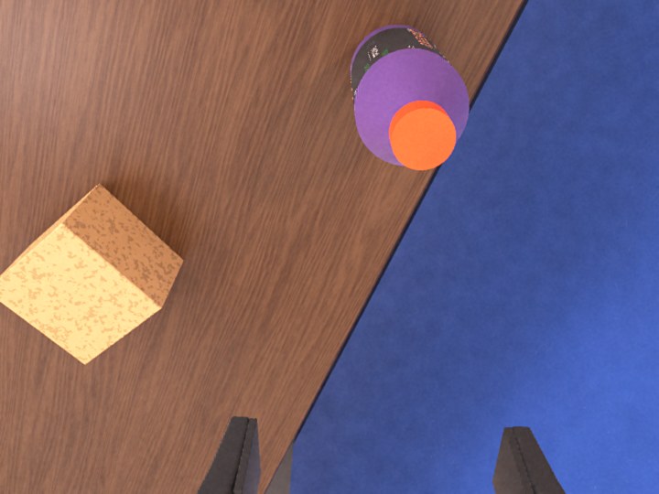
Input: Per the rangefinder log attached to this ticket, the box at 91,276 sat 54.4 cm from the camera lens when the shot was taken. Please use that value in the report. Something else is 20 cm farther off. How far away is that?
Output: 74.4 cm
